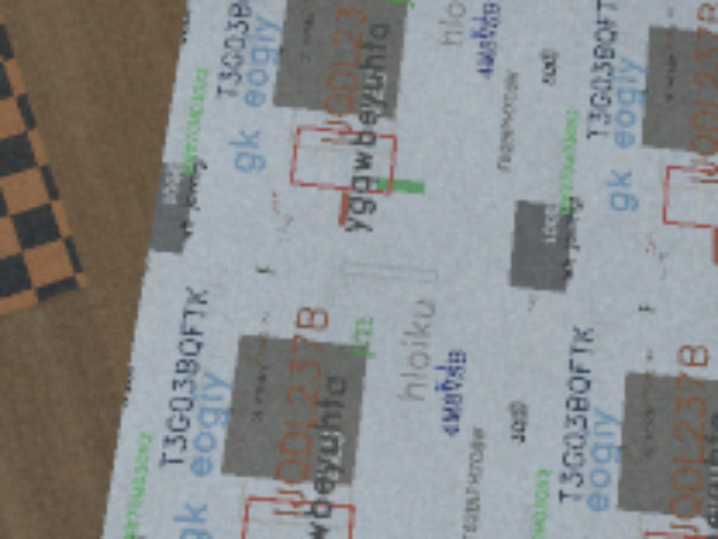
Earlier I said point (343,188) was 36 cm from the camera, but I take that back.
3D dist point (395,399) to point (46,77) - 9 cm
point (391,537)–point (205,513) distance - 3 cm
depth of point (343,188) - 22 cm
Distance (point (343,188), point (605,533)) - 8 cm
